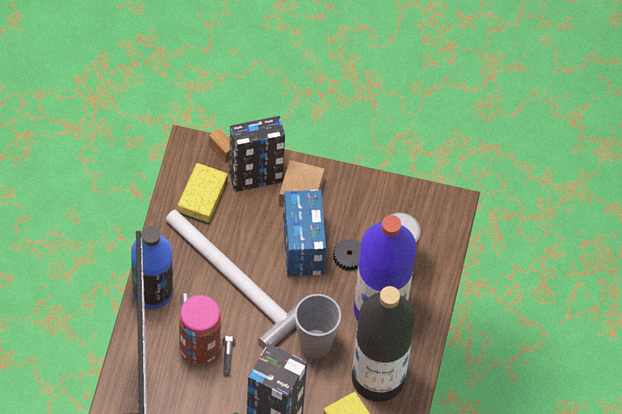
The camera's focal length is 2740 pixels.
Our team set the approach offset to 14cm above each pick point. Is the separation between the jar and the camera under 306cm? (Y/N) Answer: N
